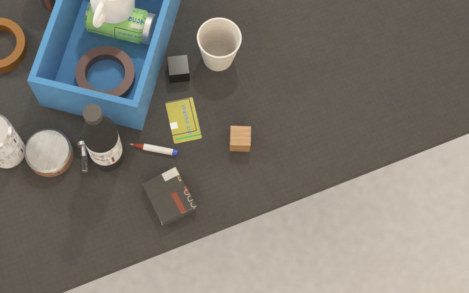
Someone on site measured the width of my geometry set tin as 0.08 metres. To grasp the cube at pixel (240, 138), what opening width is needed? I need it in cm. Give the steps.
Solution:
Distance ≈ 138.9 cm
Endpoints: (230, 138), (250, 139)
Size in pixels = √((250 - 230)² + (139 - 138)²) = 20 px
Focal length ≈ 750 px
True size = distance × size in pixels / focal length = 138.9 × 20 / 750 = 3.7 cm
